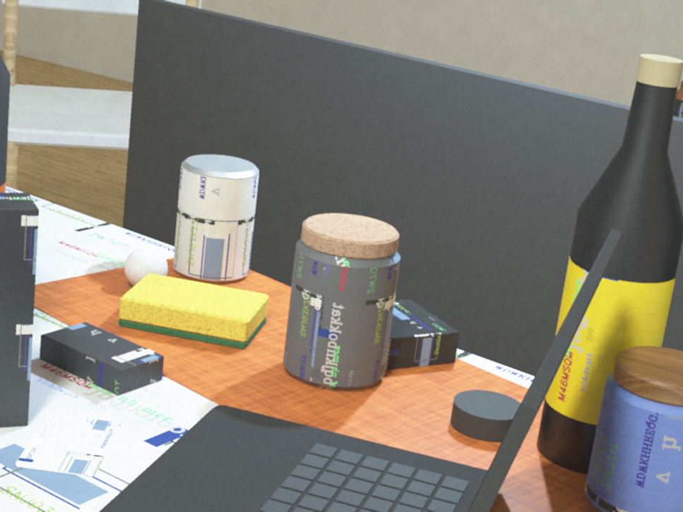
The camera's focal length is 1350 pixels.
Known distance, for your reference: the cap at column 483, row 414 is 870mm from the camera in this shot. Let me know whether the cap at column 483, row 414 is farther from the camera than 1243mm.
no
